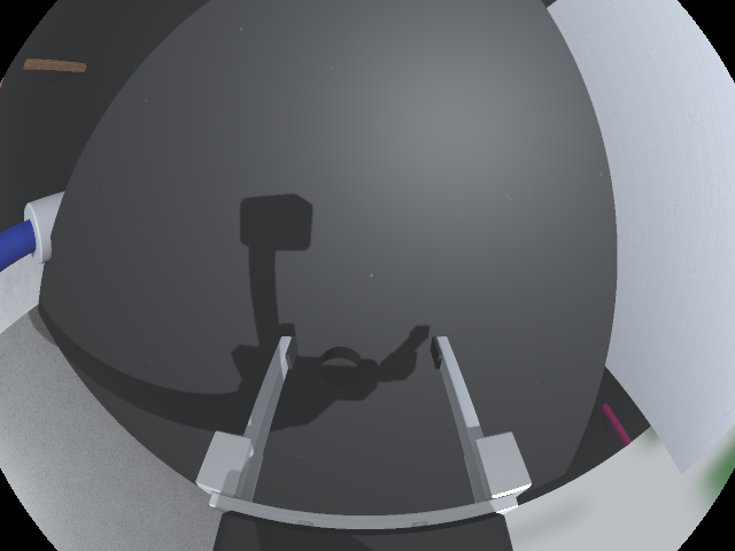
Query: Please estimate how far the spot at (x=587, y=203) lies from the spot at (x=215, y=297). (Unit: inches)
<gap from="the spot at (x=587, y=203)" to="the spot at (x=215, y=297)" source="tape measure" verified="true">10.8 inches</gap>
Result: I'll go with the given 10.8 inches.
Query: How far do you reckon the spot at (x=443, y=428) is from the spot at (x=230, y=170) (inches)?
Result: It comes to 11.1 inches.
